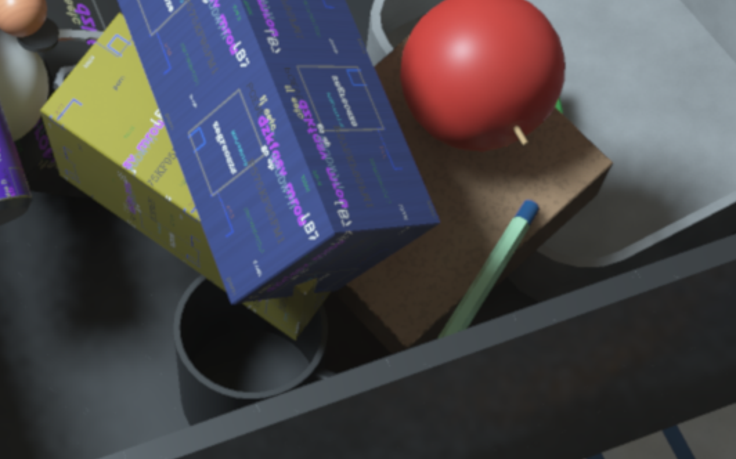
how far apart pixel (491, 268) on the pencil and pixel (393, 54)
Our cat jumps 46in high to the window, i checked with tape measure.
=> 5.3in
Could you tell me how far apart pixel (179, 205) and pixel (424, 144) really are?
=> 6.6in
